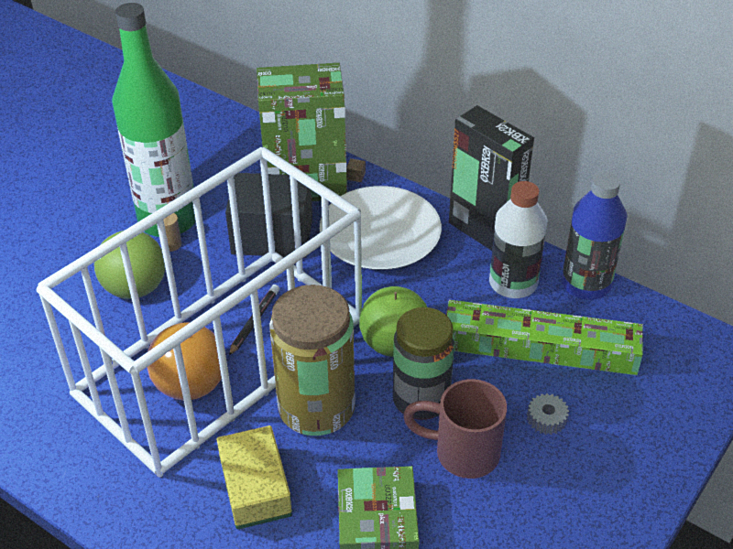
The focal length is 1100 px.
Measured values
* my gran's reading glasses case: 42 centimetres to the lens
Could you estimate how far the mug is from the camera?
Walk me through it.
Actual span ≈ 8.9 cm
Edges: (437, 449), (501, 392)
Span in pixels = √((501 − 437)² + (449 − 392)²) = 86 px
Depth = focal length × actual span ÷ span in pixels = 1100 × 8.9 ÷ 86 = 113.8 cm
